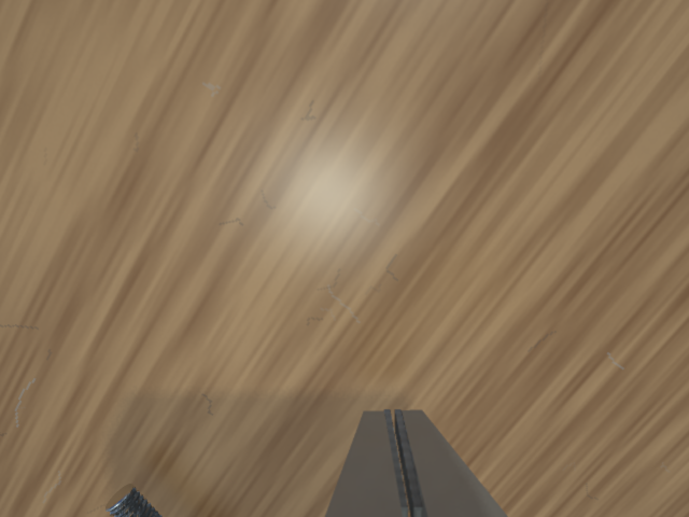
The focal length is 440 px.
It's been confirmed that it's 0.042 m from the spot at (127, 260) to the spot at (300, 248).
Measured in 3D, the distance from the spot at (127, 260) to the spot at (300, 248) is 0.042 m.
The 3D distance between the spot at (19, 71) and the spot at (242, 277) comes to 0.065 m.
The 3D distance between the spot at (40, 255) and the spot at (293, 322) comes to 0.063 m.
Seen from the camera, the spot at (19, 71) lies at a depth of 0.096 m.
